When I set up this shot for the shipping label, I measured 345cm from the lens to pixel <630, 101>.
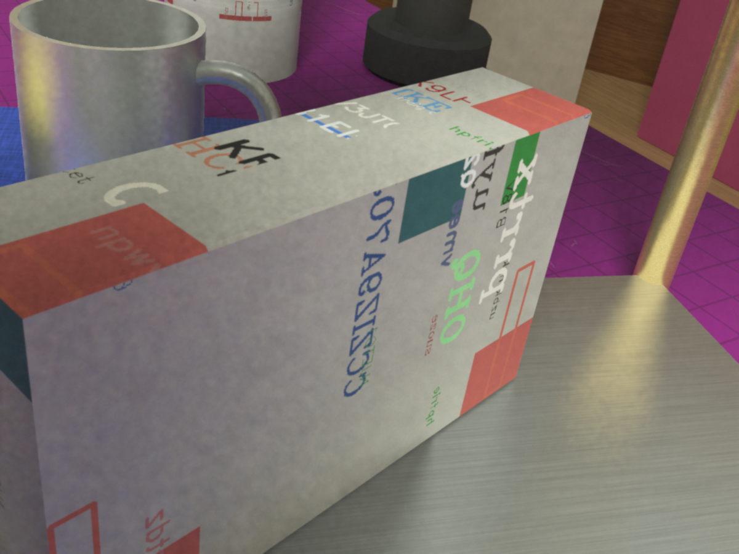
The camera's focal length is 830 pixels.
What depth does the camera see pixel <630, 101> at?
345cm
